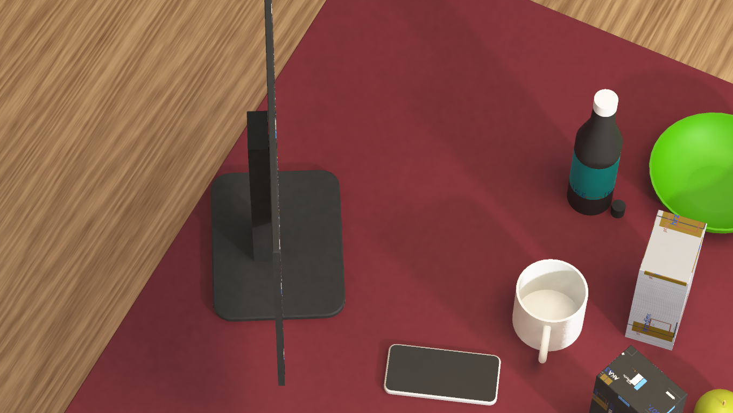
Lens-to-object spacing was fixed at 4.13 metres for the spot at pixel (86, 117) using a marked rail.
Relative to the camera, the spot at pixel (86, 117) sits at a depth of 4.13 metres.
